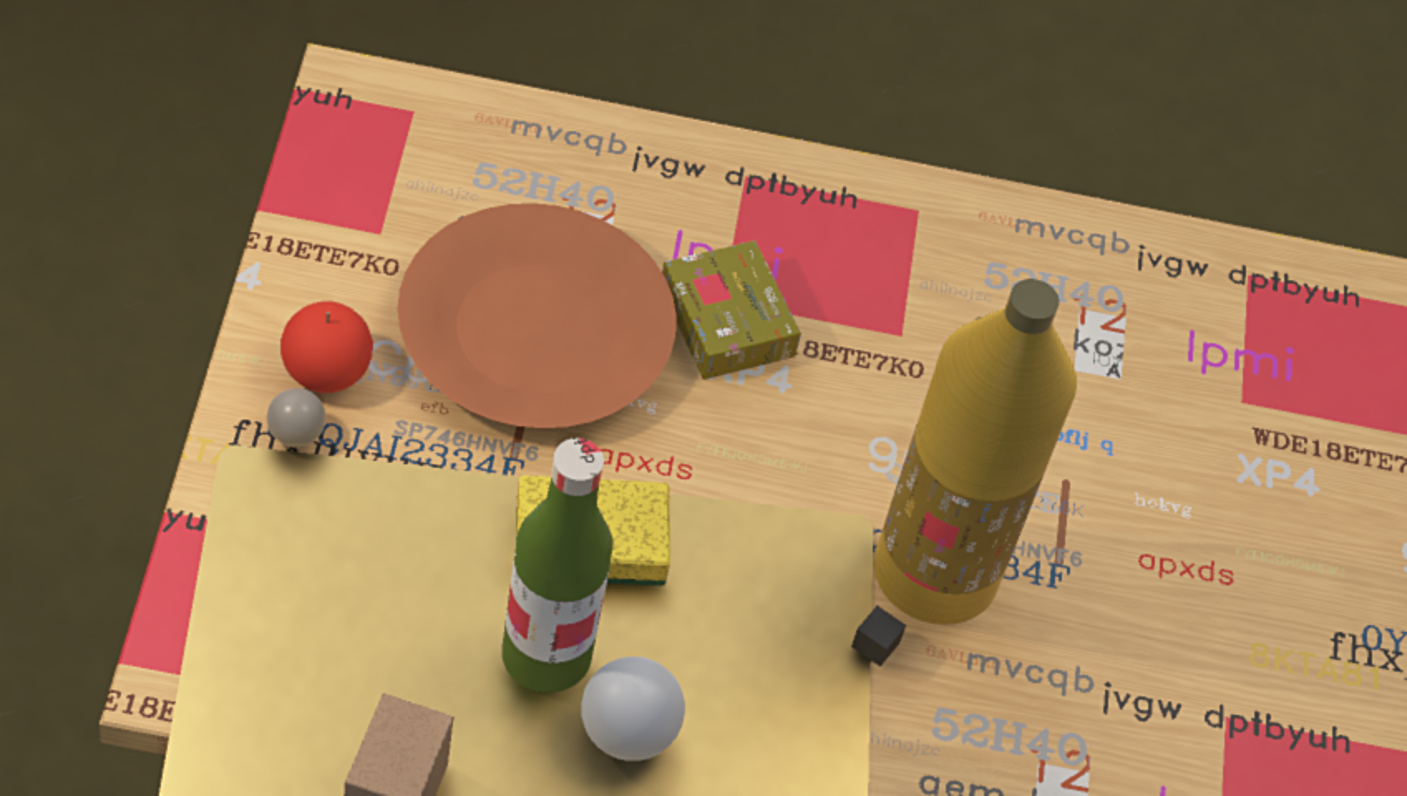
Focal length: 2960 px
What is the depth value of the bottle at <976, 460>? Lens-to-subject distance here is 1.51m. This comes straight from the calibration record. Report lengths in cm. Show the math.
Depth: about 151.0 cm (your figure)
Answer: 151.0 cm
